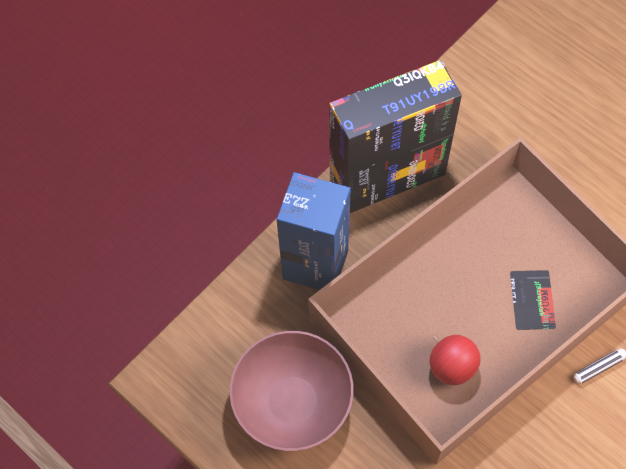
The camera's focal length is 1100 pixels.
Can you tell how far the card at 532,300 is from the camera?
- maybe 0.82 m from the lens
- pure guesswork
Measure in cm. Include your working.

Real size ≈ 8.4 cm
Edge pixels: (529, 270), (536, 328)
Size in the image = √((536 − 529)² + (328 − 270)²) = 58 px
Depth = focal length × real size / size in the image = 1100 × 8.4 / 58 = 159.3 cm
